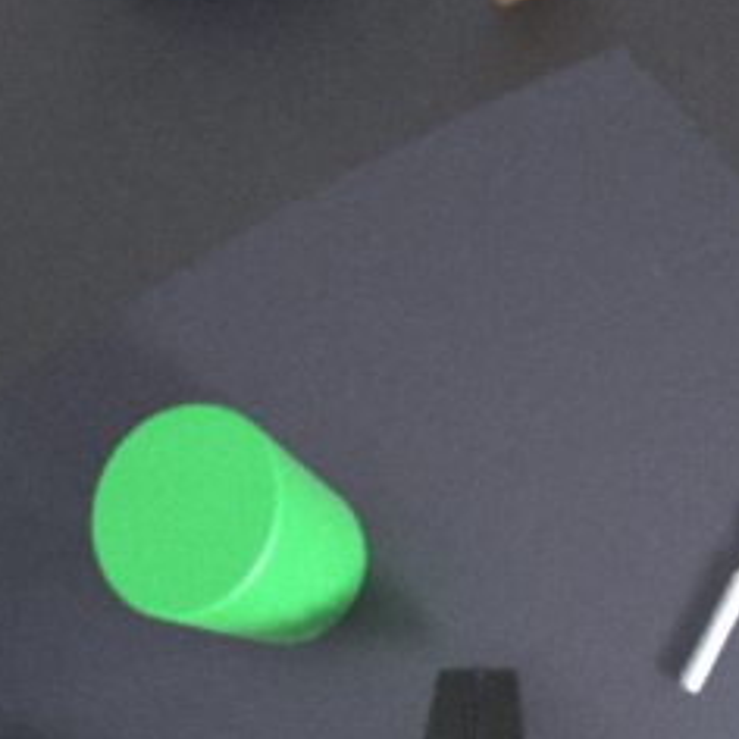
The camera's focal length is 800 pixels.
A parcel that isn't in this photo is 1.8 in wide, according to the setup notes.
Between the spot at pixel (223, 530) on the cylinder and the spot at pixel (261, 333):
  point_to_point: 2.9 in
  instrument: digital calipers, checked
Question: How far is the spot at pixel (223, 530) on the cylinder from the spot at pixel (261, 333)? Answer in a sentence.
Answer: A string stretched from the spot at pixel (223, 530) on the cylinder to the spot at pixel (261, 333) would measure 2.9 in.

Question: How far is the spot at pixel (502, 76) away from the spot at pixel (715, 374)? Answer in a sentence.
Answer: The spot at pixel (502, 76) and the spot at pixel (715, 374) are 45.6 in apart.

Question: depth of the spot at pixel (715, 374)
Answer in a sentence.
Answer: The range from the camera to the spot at pixel (715, 374) is 5.9 in.

